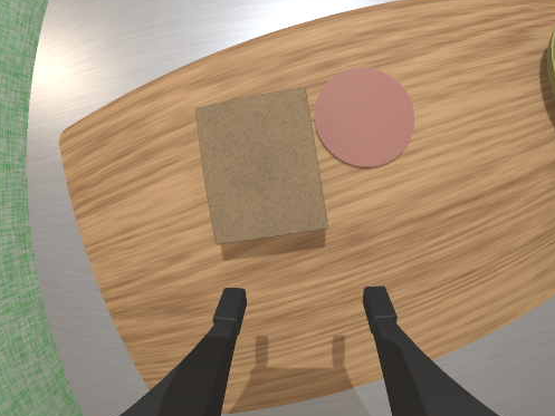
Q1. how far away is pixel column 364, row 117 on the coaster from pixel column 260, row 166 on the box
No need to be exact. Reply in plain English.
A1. Going straight from pixel column 260, row 166 on the box to pixel column 364, row 117 on the coaster covers 4in.

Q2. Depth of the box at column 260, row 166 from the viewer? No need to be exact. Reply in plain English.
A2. The box at column 260, row 166 is at a depth of 9in.

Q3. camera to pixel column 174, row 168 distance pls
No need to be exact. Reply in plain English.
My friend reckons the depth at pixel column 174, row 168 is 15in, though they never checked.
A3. Relative to the camera, pixel column 174, row 168 sits at a depth of 10in.

